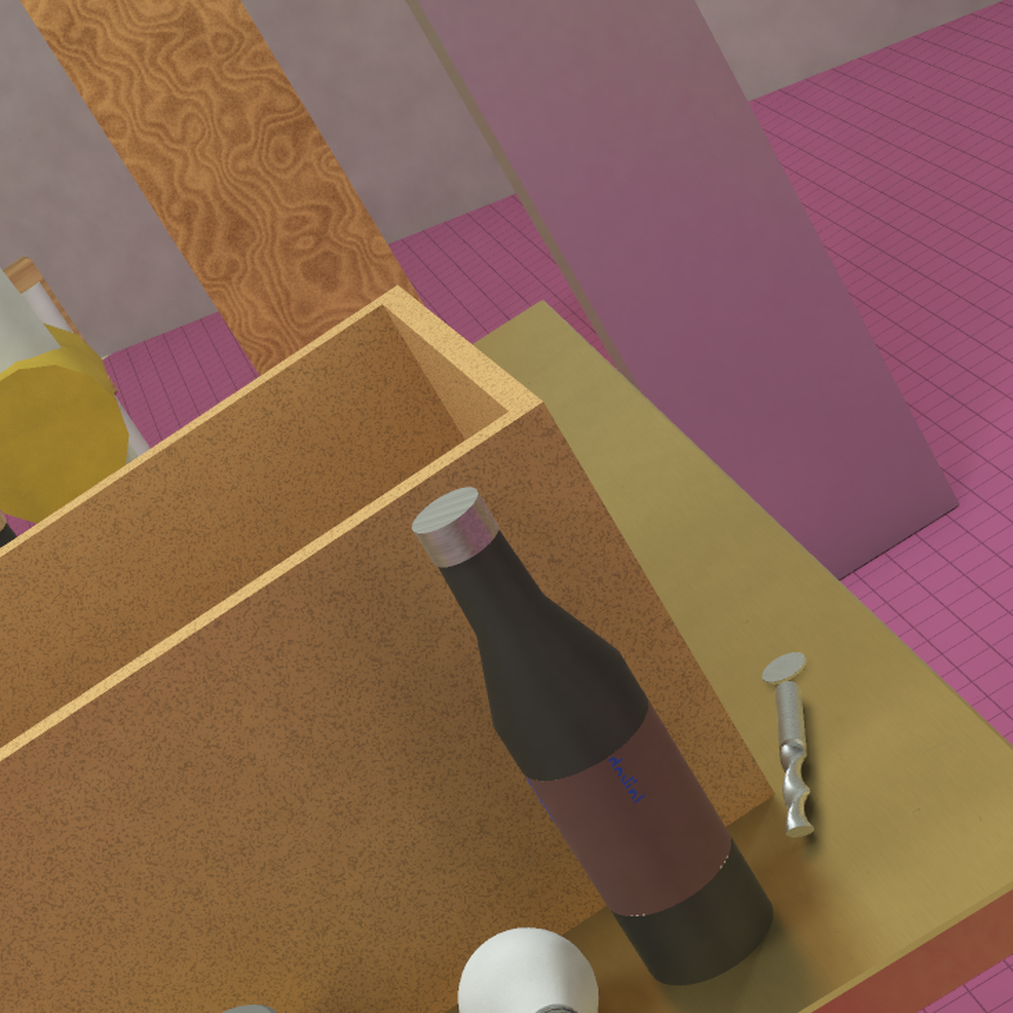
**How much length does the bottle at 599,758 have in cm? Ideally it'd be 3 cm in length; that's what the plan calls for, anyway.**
24 cm.

